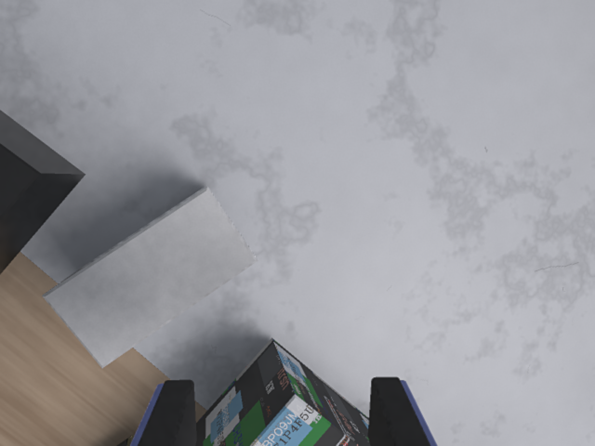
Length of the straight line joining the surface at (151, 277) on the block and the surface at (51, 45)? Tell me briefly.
The distance is about 0.128 m.
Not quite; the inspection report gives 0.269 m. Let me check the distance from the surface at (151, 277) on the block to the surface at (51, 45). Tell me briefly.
It's 0.269 m.
